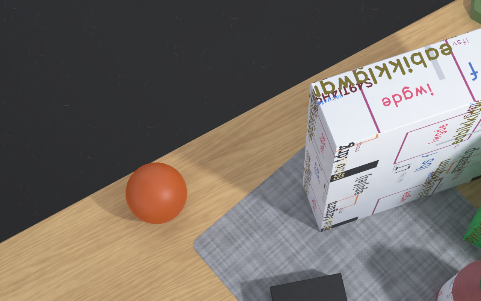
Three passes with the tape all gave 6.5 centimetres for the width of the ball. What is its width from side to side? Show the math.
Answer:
Real size: about 6.5 cm, as given
No estimate is needed, so the answer is 6.5 cm.
